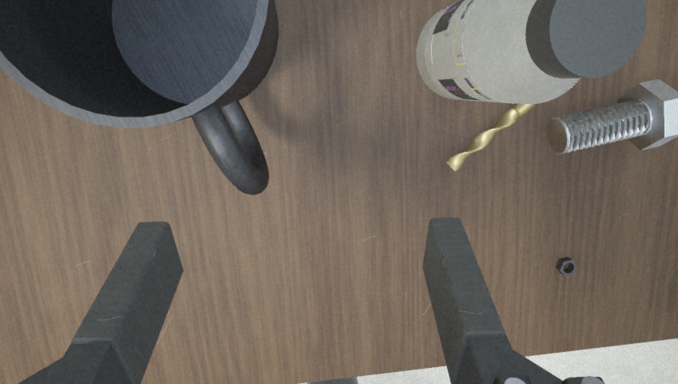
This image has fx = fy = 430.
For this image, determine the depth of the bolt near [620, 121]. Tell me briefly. Close to 21.9 cm.
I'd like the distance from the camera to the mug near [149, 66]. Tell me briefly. Approximately 20.7 cm.
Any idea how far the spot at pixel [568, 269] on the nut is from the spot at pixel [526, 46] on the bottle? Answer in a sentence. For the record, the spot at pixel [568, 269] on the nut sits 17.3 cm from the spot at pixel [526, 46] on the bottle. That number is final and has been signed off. I get 17.3 cm.
